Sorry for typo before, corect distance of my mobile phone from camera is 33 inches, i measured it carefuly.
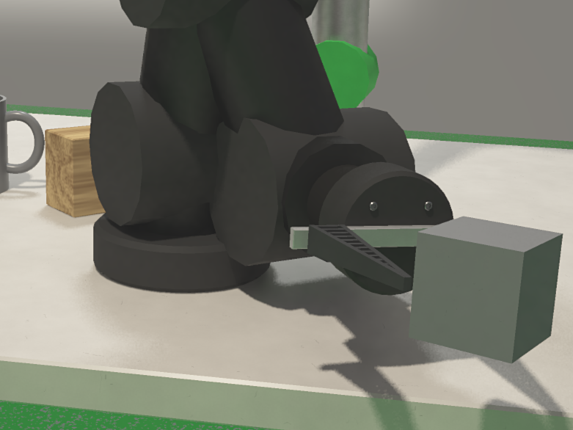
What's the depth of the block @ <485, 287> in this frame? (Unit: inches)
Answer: 17.4 inches
